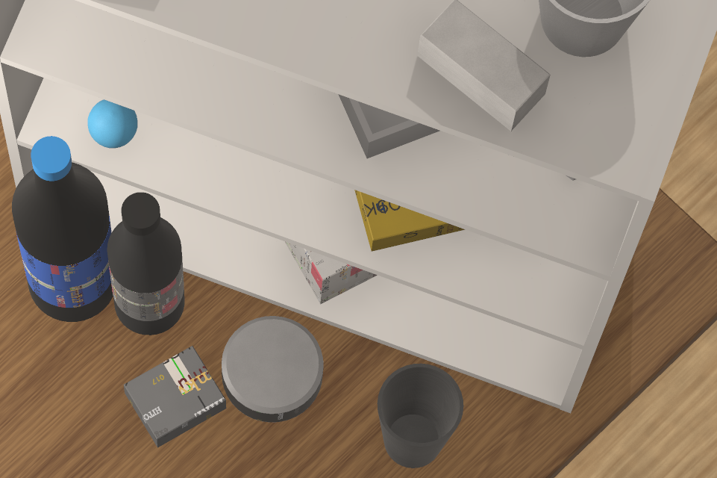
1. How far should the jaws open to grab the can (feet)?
Probably around 0.3 ft.
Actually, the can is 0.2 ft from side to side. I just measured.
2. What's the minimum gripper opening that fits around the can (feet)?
0.2 ft
